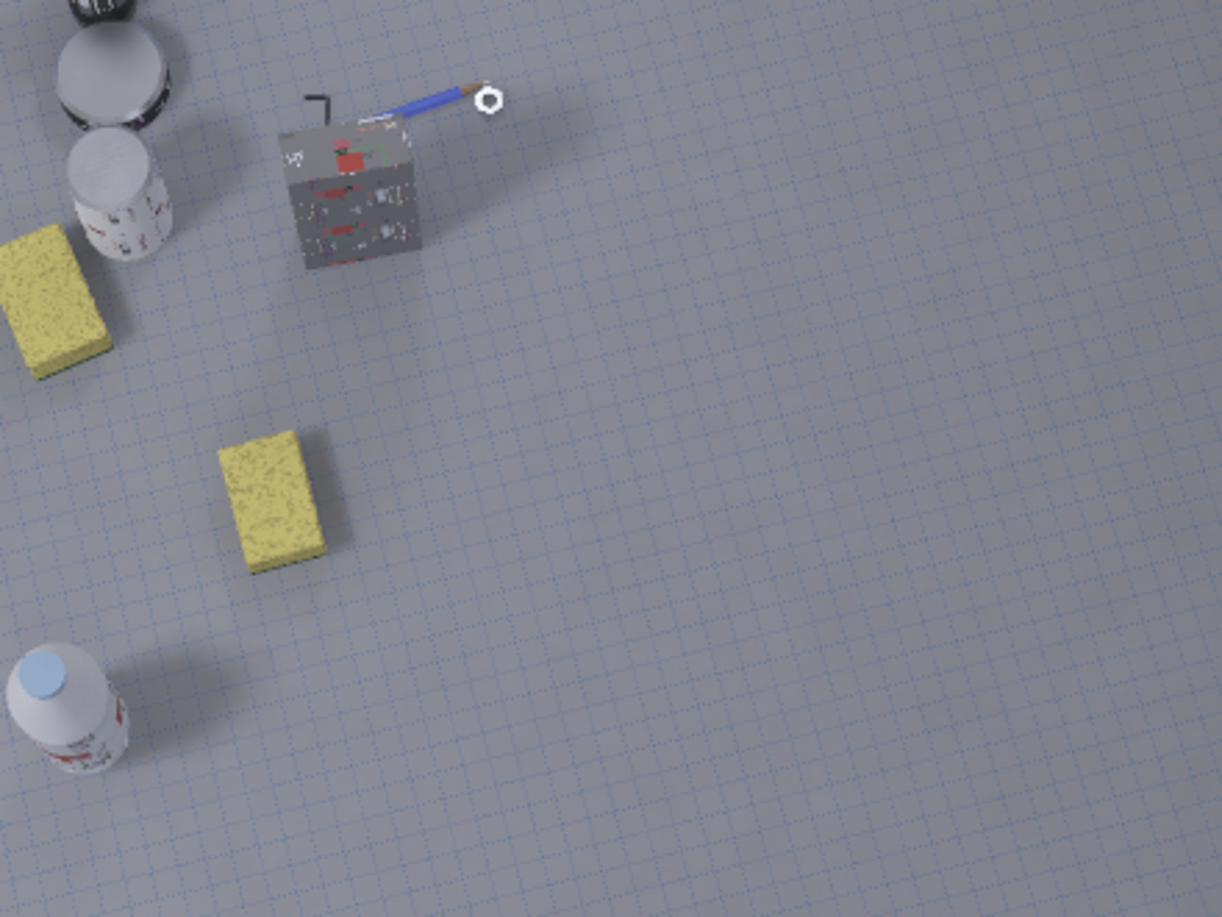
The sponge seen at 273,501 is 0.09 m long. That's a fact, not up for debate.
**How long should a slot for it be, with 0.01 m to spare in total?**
It works out to 0.1 m.

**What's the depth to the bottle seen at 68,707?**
The bottle seen at 68,707 is at a depth of 2.05 m.

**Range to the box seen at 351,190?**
The box seen at 351,190 sits 2.17 m from the camera.

